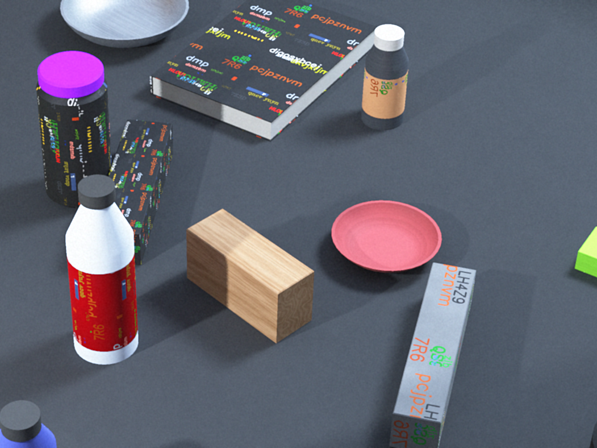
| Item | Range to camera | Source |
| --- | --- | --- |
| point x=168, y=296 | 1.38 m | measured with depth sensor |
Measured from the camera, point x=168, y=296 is 1.38 m away.
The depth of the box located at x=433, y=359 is 1.27 m.
